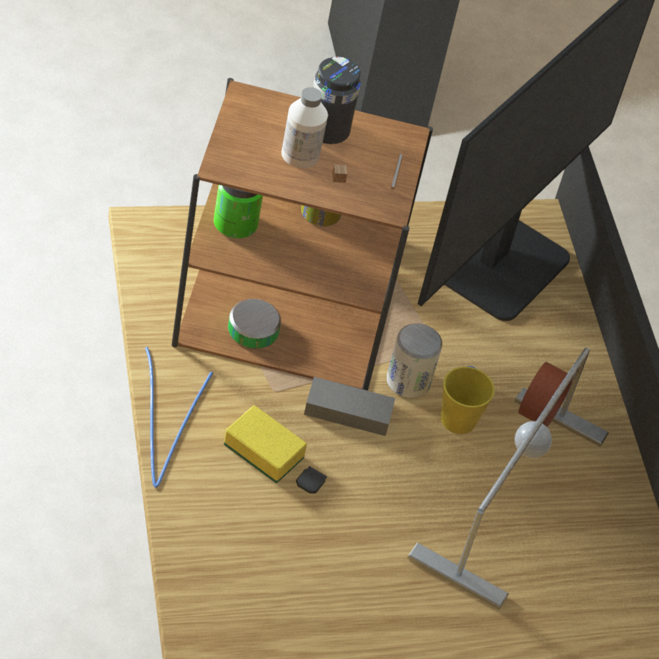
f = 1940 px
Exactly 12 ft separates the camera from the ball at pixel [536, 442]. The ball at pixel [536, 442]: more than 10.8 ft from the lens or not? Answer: yes
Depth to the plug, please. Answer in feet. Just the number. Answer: 12.3
